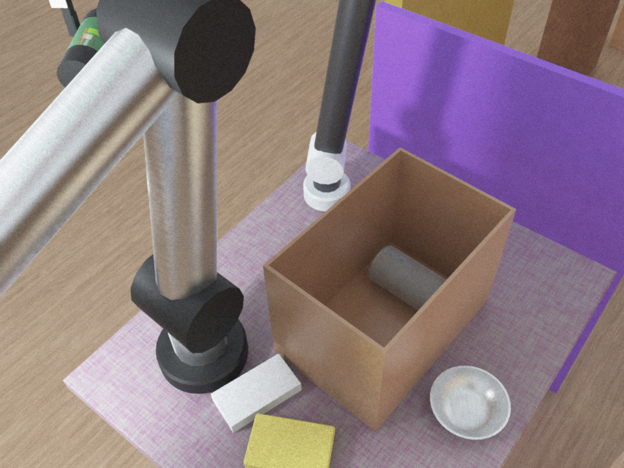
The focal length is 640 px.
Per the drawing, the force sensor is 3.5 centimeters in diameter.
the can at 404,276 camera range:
101.9 centimeters
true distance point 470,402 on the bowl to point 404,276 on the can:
21.3 centimeters
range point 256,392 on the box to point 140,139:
162.1 centimeters
